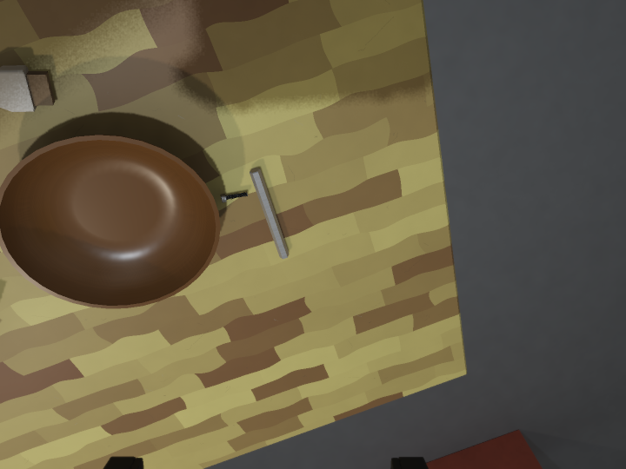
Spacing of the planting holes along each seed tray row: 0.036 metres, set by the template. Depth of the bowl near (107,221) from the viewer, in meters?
0.355 metres
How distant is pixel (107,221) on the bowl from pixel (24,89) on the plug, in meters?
0.1 metres
